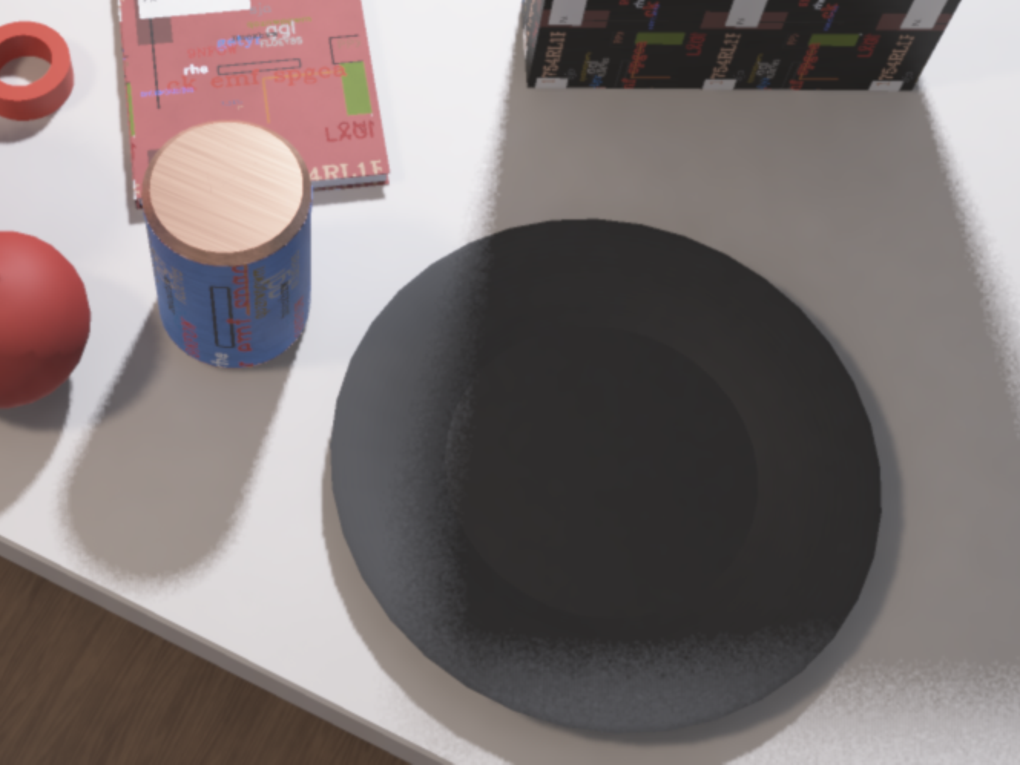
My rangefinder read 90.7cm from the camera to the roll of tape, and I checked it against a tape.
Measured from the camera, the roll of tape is 90.7cm away.
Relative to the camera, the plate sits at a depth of 80.4cm.
